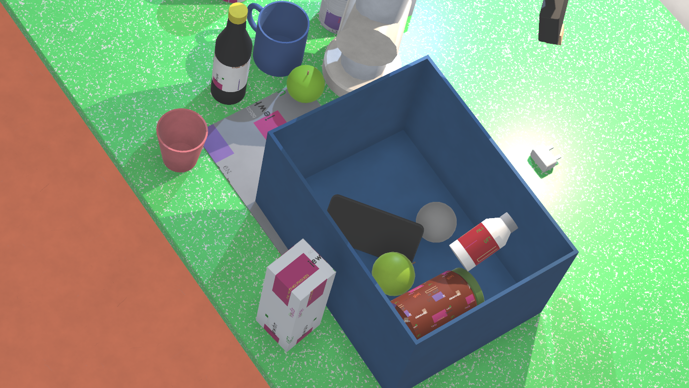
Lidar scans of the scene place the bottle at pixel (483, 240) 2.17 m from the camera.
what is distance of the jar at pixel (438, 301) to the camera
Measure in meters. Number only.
2.15

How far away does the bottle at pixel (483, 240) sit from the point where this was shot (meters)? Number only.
2.17

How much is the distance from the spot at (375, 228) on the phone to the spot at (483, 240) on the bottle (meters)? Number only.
0.22

